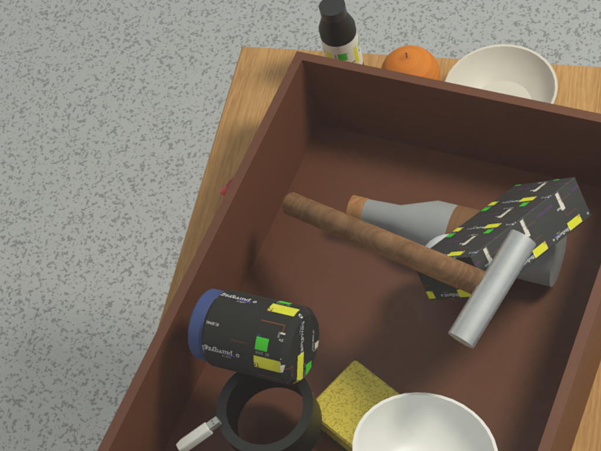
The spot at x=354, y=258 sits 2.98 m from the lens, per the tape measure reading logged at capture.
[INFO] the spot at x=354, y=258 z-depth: 2.98 m
